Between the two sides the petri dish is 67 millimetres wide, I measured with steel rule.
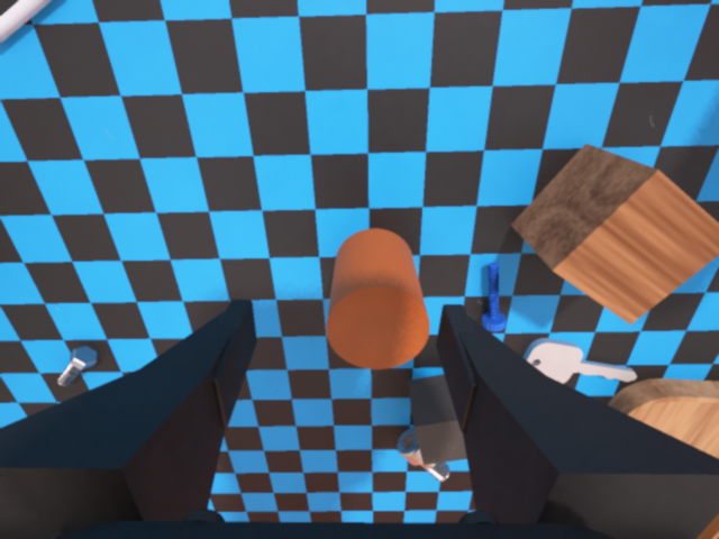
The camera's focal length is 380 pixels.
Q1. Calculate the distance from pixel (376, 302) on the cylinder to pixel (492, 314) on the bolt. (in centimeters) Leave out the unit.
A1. 7

